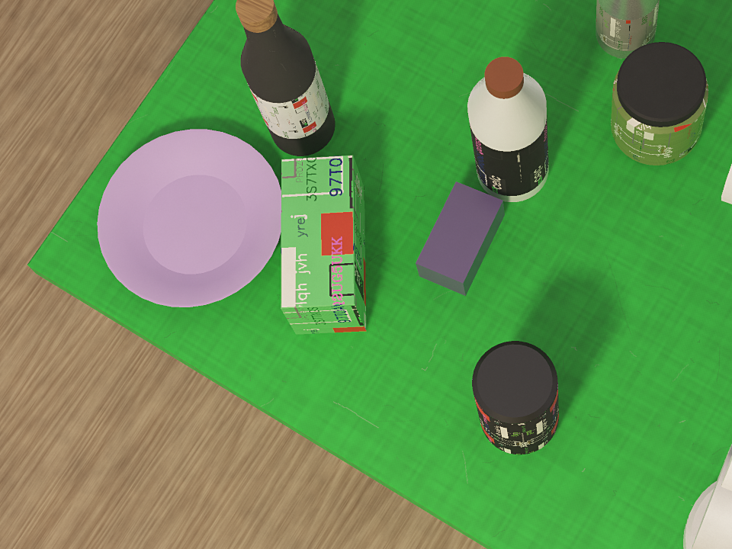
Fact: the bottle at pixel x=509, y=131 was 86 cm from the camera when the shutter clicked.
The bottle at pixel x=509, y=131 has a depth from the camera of 86 cm.
